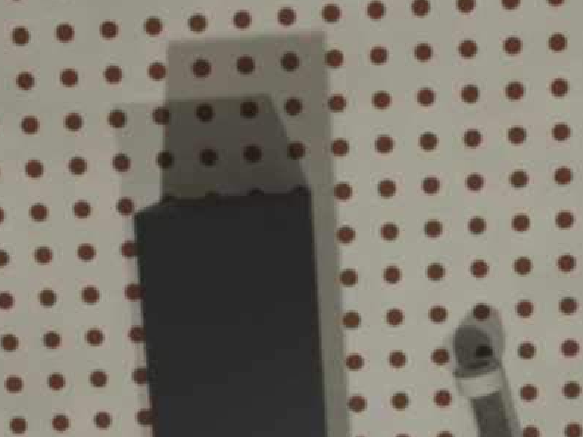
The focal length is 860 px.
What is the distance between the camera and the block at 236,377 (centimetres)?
18.9 cm
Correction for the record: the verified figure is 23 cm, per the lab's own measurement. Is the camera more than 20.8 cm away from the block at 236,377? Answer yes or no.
yes
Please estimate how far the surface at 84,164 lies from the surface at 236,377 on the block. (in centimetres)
8.4 cm
